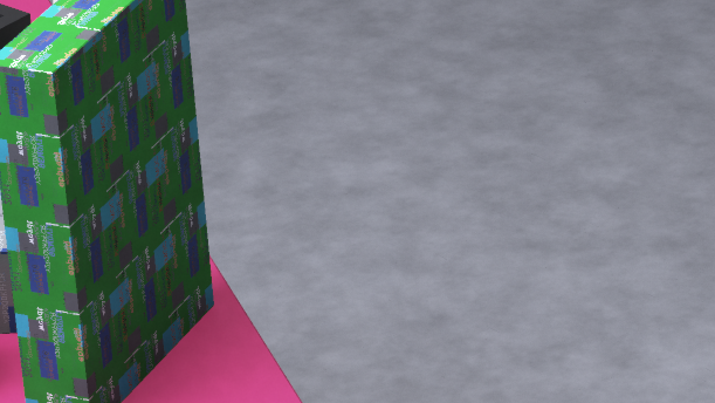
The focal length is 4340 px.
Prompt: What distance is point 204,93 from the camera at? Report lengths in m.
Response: 5.61 m

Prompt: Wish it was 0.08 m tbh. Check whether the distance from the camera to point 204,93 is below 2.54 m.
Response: No

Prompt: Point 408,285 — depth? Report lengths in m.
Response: 5.12 m

